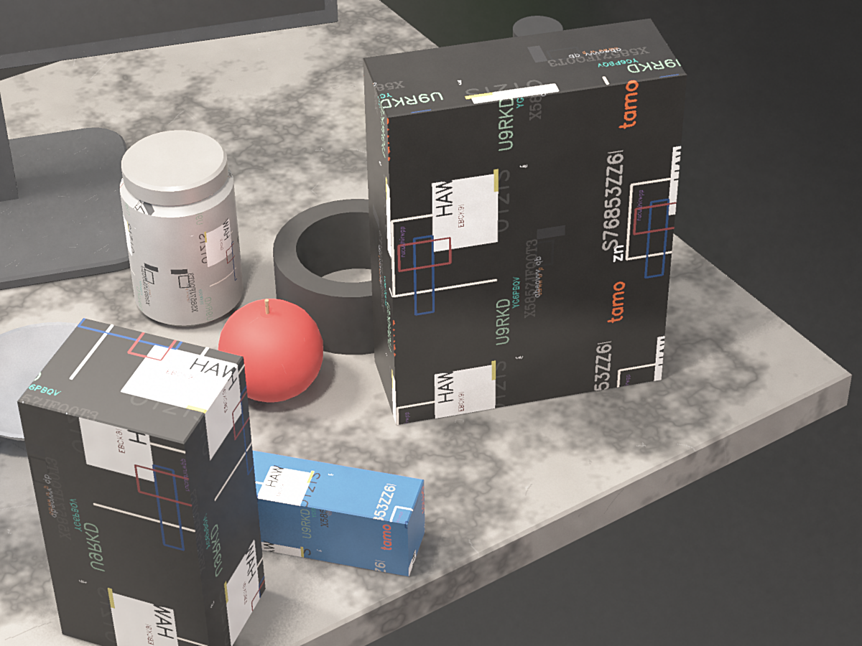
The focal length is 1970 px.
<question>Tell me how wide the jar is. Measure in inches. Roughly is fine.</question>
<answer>3 in</answer>
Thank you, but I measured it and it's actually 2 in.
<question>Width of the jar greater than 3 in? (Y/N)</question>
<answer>N</answer>
